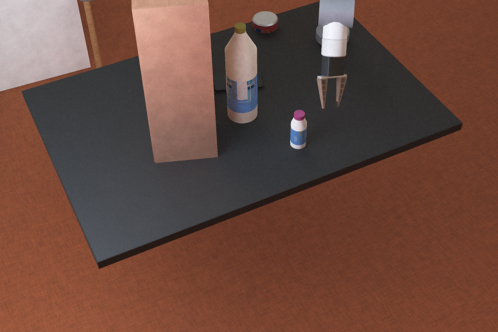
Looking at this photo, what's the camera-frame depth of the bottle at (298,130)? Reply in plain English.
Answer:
The camera is 207 cm from the bottle at (298,130).
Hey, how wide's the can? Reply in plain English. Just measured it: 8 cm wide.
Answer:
You said it's 8 cm.
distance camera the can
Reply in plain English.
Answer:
The depth is 239 cm.
